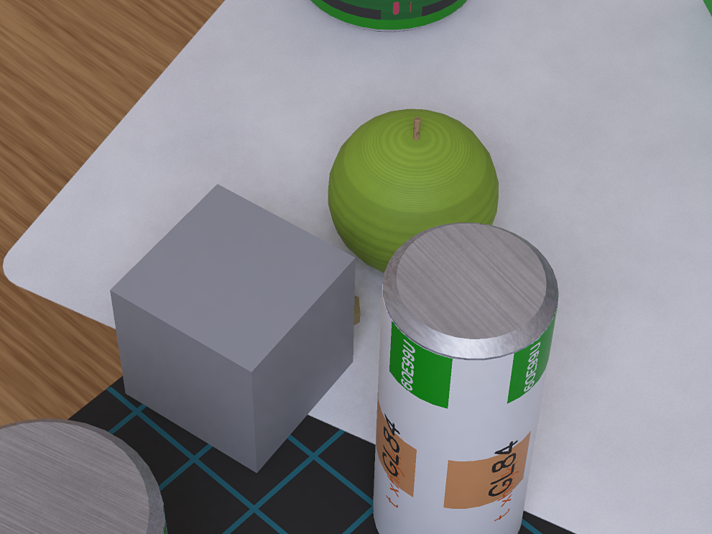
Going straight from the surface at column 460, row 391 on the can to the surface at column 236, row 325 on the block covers 109 mm.
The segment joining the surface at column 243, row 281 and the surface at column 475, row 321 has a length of 126 mm.
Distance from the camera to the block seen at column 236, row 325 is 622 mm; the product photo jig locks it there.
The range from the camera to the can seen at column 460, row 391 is 538 mm.
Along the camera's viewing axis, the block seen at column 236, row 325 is 622 mm out.
